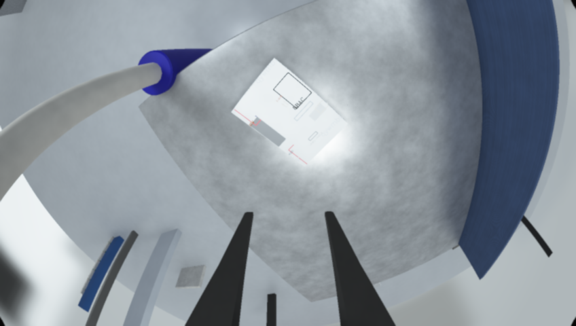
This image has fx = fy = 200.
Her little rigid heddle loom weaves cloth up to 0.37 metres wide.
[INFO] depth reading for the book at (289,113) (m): 0.36
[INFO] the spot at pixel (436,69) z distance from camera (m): 0.32
